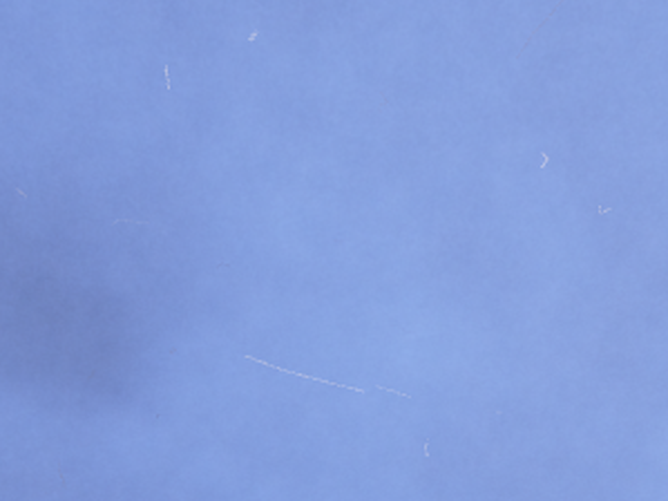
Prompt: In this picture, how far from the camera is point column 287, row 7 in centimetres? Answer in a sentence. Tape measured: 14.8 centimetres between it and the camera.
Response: In camera coordinates, point column 287, row 7 has a depth of 14.8 centimetres.

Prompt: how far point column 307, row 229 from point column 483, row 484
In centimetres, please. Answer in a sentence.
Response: The vector from point column 307, row 229 to point column 483, row 484 has a length of 7.9 centimetres.

